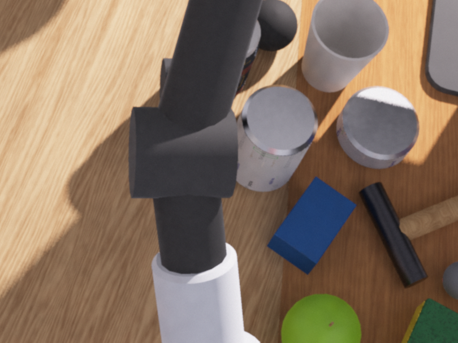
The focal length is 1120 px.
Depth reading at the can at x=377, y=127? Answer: roughly 46.3 inches
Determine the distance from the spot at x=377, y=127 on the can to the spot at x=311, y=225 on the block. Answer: roughly 5.4 inches
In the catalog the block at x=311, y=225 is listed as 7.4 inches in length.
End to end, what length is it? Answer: 7.4 inches
